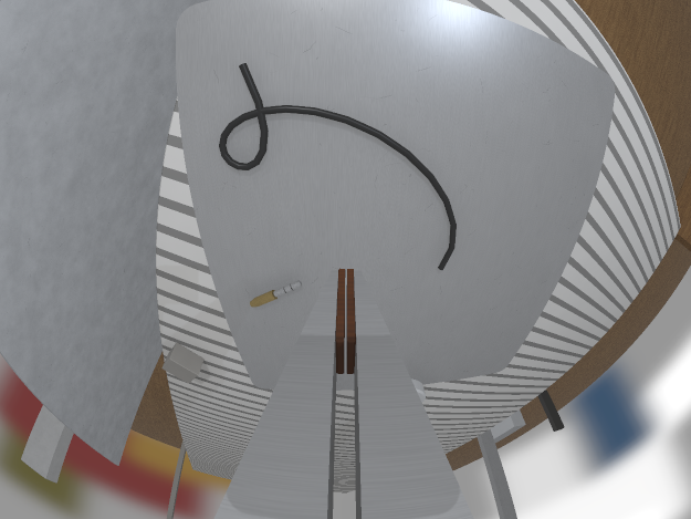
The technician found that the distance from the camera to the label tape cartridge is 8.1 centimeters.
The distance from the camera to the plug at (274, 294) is 25.1 centimeters.
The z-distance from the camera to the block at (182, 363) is 29 centimeters.
